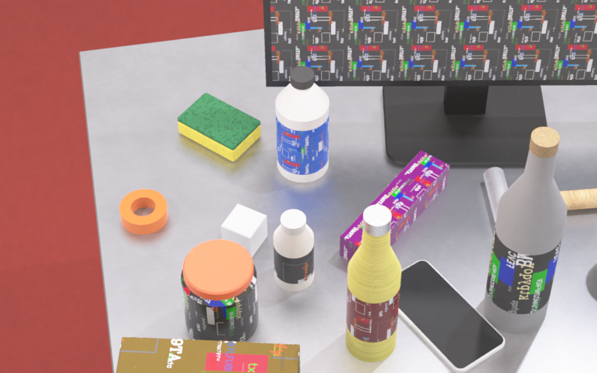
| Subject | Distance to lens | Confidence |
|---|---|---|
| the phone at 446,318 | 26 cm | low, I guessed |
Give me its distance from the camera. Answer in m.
1.68 m

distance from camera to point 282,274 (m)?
1.7 m

